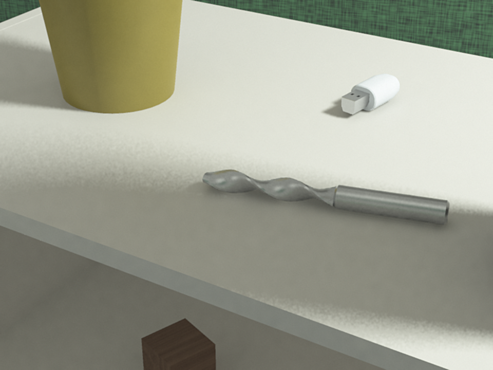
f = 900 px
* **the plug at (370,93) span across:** 1.4 centimetres
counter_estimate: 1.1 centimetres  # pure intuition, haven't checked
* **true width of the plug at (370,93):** 1.4 centimetres
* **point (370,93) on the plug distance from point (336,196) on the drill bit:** 9.6 centimetres
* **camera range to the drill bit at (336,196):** 34.9 centimetres
